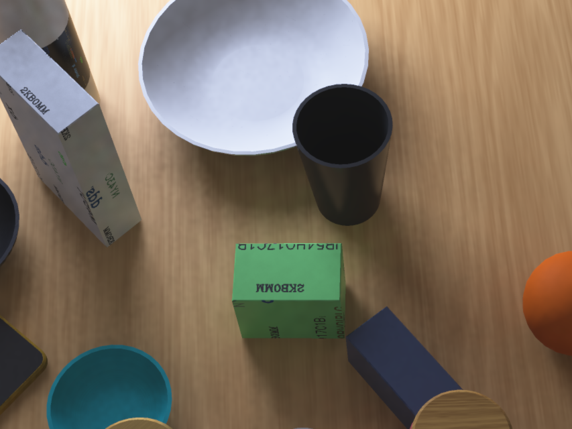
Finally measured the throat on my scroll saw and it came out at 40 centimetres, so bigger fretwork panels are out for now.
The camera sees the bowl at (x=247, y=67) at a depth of 109 centimetres.
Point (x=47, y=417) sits 93 centimetres from the camera.
